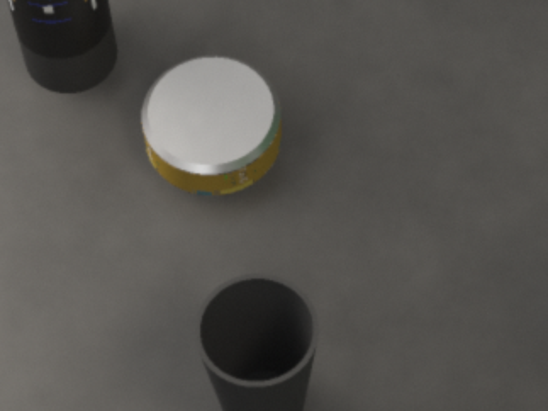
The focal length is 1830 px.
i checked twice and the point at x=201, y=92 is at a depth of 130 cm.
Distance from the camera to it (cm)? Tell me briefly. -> 130cm.
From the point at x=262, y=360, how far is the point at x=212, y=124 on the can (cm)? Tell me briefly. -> Straight line: 17.6cm.
